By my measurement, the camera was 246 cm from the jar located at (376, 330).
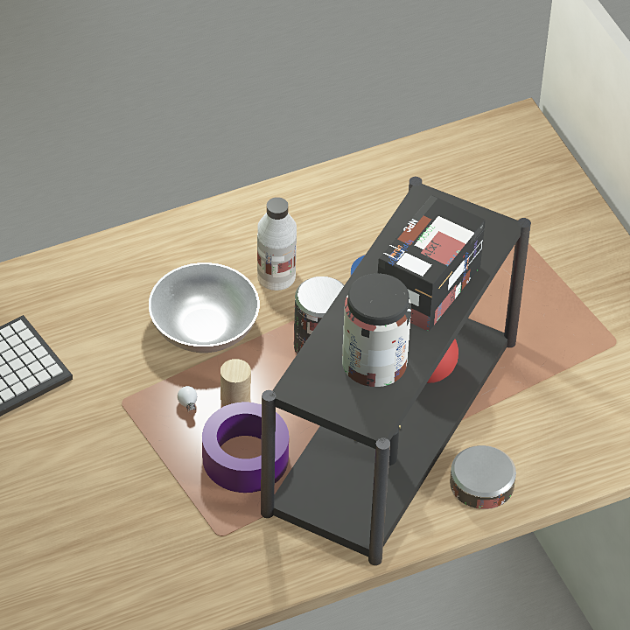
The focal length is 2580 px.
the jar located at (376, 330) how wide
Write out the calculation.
Depth = 246.0 cm (as stated)
Endpoints: (344, 328), (409, 331)
Size in pixels = sqrt((409 - 344)**2 + (331 - 328)**2) = 65 px
Actual size = depth * size in pixels / focal length = 246.0 * 65 / 2580 = 6.2 cm
